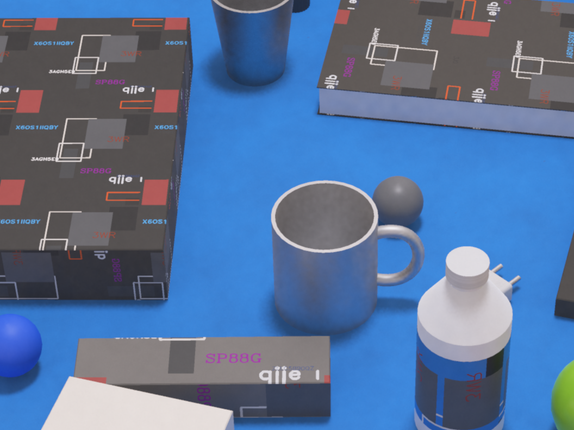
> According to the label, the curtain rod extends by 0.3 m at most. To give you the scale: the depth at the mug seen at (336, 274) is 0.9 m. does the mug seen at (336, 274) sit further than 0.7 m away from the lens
yes
